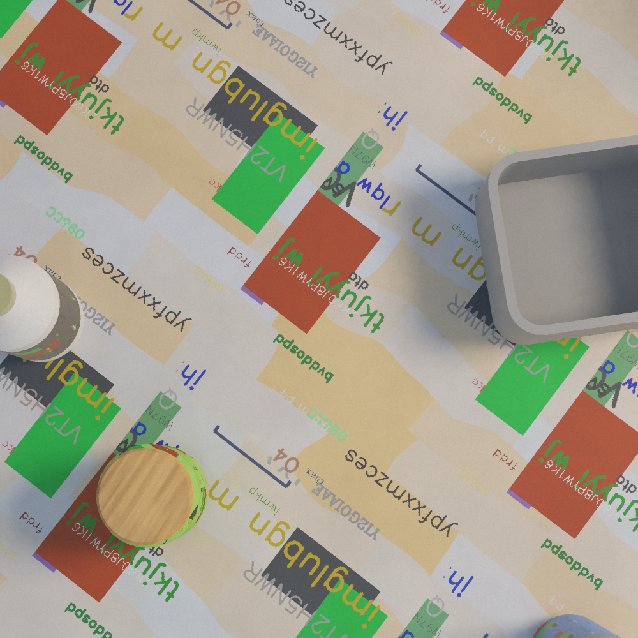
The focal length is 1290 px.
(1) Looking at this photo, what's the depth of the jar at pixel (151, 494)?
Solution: about 926 mm
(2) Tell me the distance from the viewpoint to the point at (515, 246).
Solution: about 1044 mm
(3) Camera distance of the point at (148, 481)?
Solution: about 927 mm
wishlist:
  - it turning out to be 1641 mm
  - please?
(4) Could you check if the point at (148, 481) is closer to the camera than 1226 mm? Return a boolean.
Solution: true
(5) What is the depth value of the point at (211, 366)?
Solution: about 1036 mm
